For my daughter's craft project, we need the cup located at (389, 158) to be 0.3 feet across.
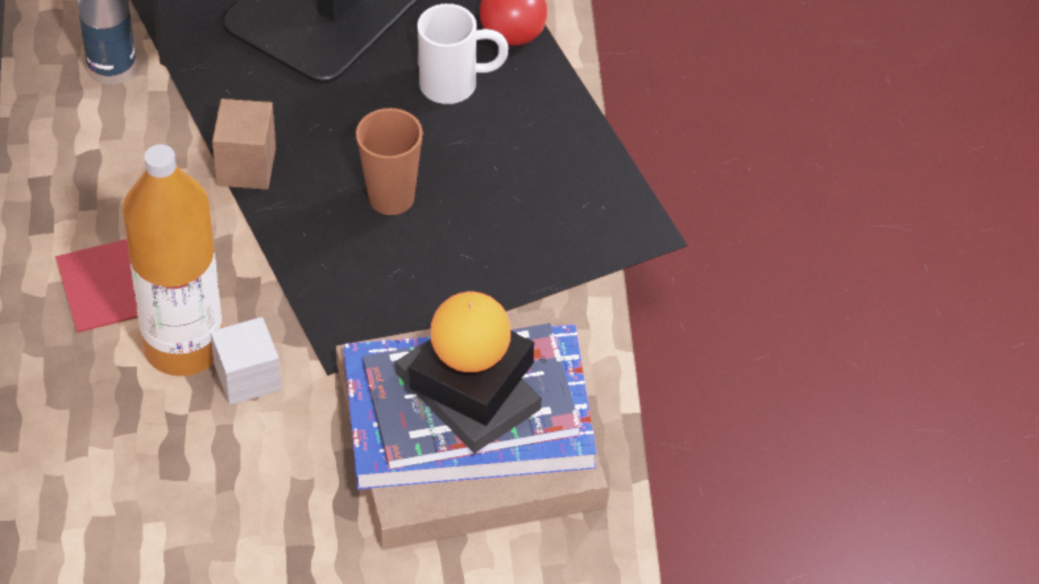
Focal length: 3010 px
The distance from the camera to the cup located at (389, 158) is 10.7 feet.
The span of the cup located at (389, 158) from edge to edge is 0.2 feet.
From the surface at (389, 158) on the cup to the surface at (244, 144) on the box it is 0.6 feet.
